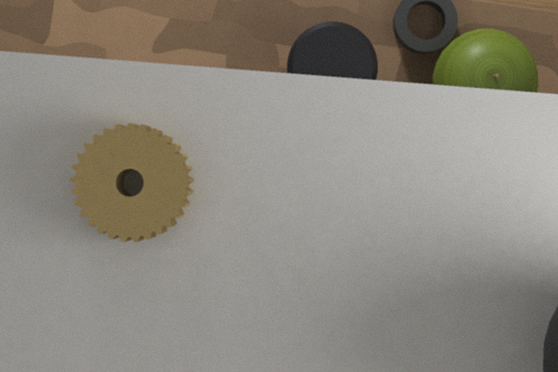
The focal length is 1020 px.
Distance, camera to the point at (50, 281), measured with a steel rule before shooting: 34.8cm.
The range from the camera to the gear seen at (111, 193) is 33.3cm.
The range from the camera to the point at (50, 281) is 34.8cm.
